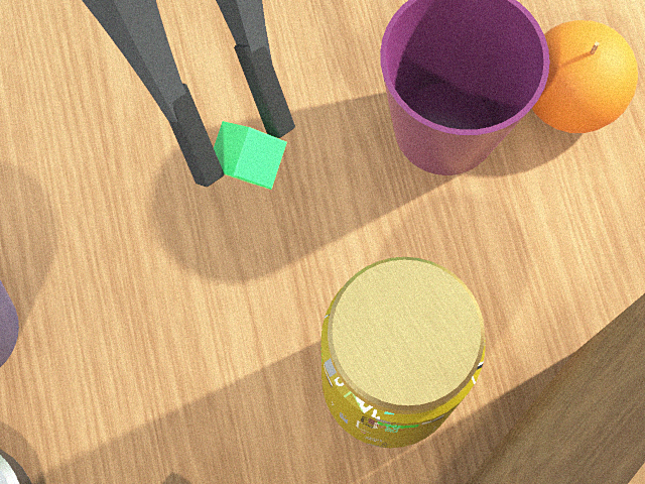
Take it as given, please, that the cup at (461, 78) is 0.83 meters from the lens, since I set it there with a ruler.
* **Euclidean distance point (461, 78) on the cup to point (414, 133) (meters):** 0.12
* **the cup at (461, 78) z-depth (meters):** 0.83
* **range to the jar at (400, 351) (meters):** 0.6
